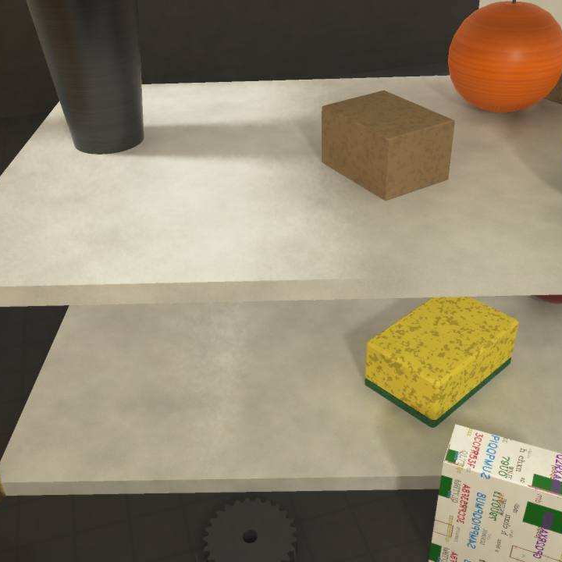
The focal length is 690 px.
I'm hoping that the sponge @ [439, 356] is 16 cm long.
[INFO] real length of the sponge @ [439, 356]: 10.1 cm.
